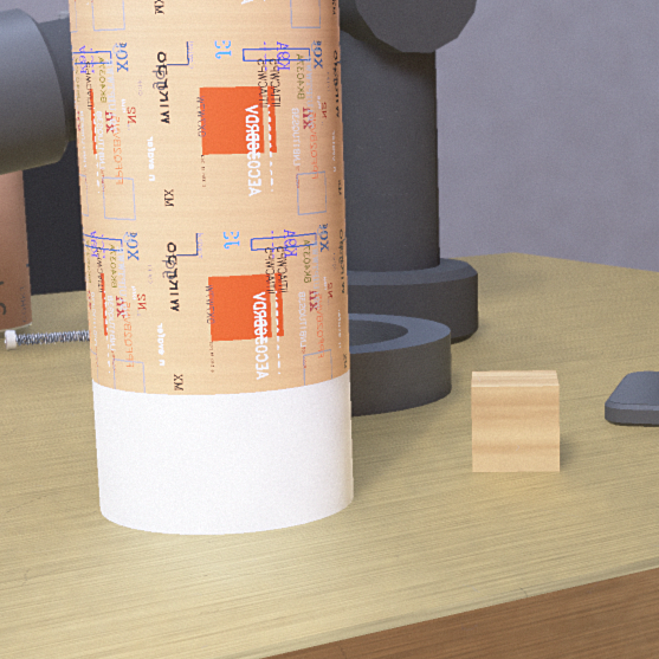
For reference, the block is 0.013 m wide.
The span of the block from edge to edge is 0.013 m.
